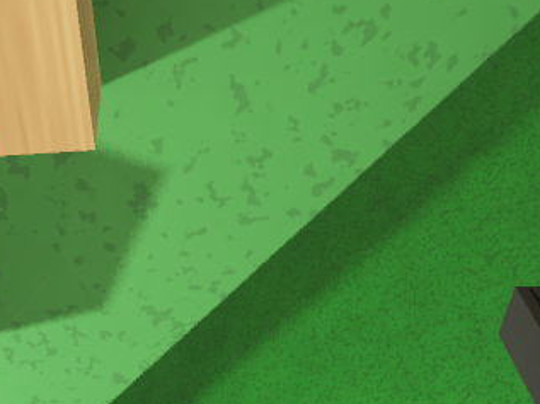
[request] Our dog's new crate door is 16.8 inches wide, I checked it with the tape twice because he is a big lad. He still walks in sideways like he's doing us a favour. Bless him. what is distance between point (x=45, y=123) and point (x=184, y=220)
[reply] 3.9 inches.
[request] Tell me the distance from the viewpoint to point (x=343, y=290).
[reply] 33.5 inches.
